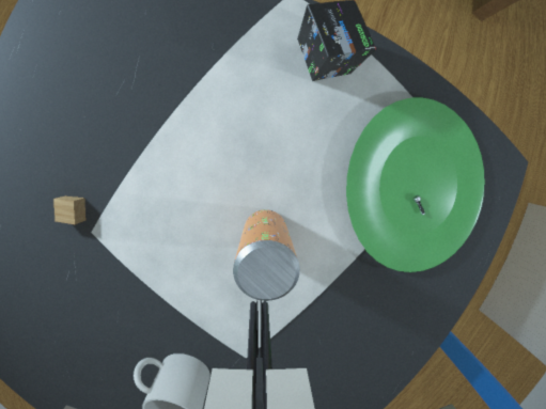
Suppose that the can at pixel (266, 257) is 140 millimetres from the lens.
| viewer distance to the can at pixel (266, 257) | 140 millimetres |
